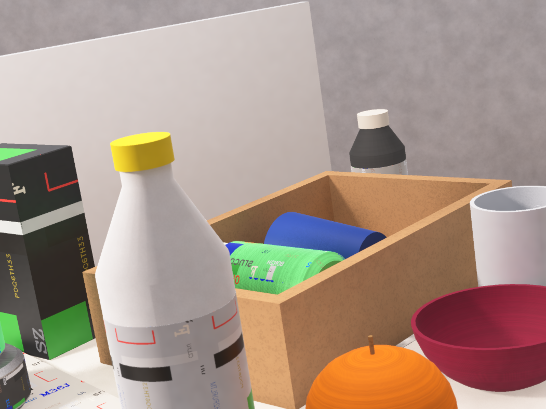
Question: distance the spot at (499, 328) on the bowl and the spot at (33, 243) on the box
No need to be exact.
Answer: In the real scene, the spot at (499, 328) on the bowl and the spot at (33, 243) on the box are separated by 36 centimetres, point to point.

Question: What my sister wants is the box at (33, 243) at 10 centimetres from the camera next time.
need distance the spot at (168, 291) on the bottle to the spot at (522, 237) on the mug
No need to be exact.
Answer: Measured in 3D, the distance from the spot at (168, 291) on the bottle to the spot at (522, 237) on the mug is 31 centimetres.

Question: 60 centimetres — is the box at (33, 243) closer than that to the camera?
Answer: No

